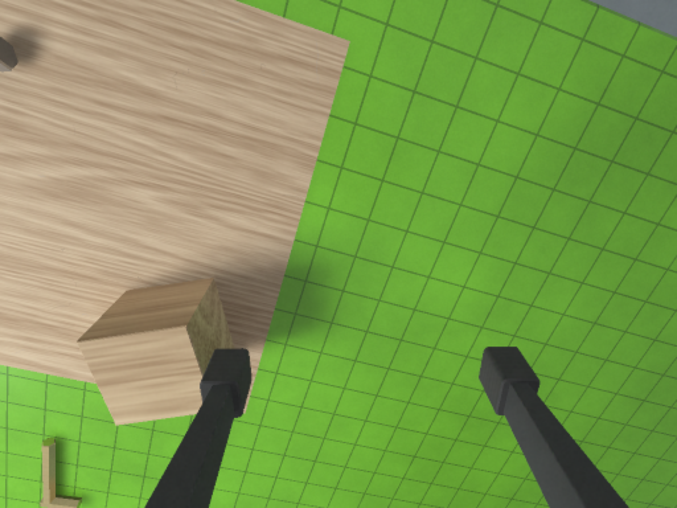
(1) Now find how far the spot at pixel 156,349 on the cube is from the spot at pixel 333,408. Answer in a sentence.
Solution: I get 13 cm.
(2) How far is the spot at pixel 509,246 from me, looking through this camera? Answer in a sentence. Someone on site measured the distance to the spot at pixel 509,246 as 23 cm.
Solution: It's 23 cm.
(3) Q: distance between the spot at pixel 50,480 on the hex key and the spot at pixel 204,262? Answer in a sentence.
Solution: I get 20.4 cm.
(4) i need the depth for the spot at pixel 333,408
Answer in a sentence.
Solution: The depth is 27 cm.
